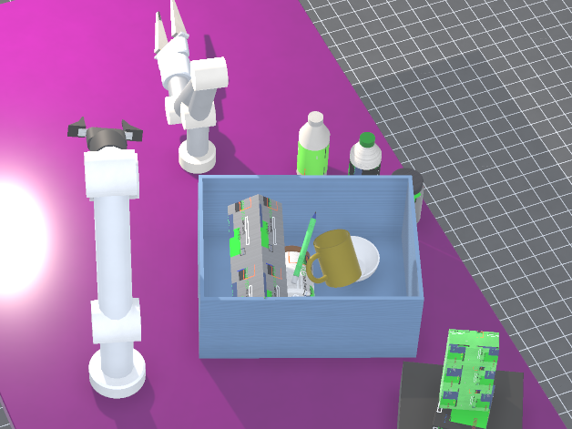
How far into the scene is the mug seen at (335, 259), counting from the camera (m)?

About 4.16 m.

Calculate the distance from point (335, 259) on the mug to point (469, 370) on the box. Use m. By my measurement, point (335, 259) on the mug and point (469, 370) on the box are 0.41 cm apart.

0.41 cm can't be right. It looks like about 0.41 m.

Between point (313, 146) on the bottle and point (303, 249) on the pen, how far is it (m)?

Straight line: 0.28 m.

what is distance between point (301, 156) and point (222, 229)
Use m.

About 0.22 m, straight-line.

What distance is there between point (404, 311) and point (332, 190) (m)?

Close to 0.31 m.

